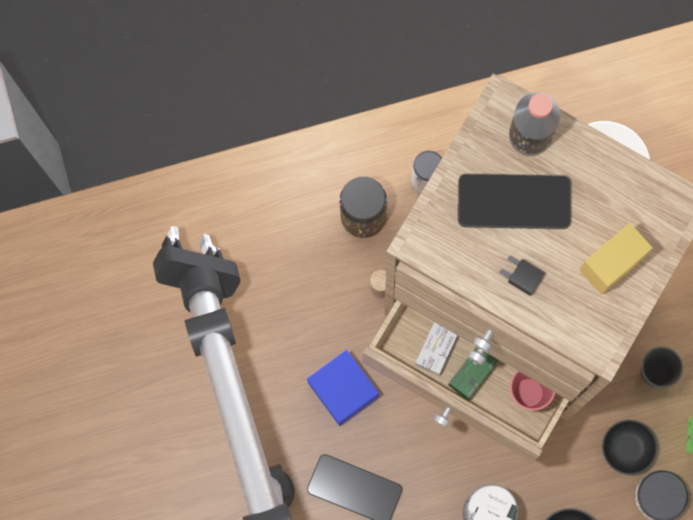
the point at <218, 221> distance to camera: 323 cm.
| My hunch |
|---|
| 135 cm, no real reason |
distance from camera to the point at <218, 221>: 323 cm.
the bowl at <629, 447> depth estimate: 315 cm.
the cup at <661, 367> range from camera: 317 cm.
